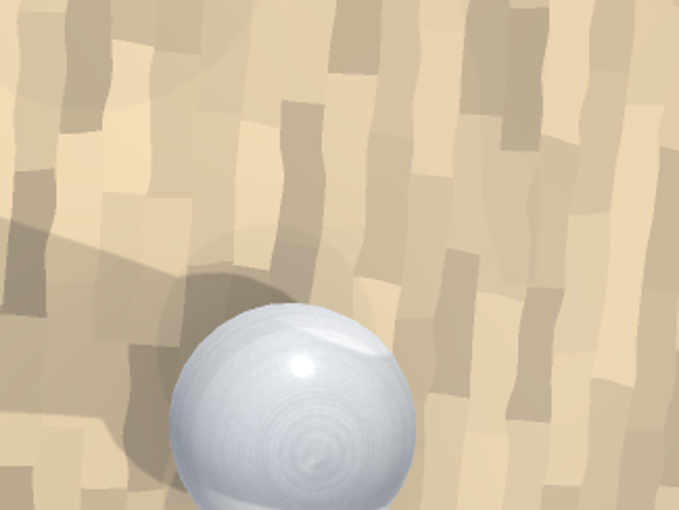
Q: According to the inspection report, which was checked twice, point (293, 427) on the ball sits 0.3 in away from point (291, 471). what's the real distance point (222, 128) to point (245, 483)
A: 3.1 in
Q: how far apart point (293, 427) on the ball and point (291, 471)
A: 0.3 in
